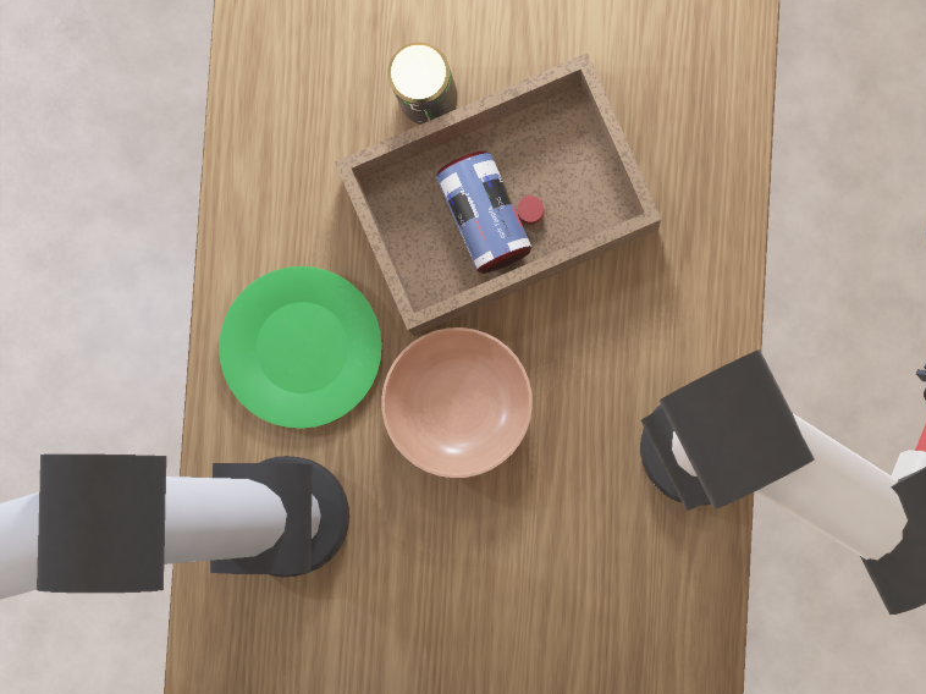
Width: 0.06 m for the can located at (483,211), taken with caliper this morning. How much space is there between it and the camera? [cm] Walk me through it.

Actual span = 6.0 cm (as stated)
Opposite edges: (457, 223), (509, 200)
Span in the image = sqrt((509 - 457)^2 + (223 - 200)^2) = 57 px
Focal length: about 1770 px
Depth = focal length * actual span / span in the image = 1770 * 6.0 / 57 = 186.3 cm
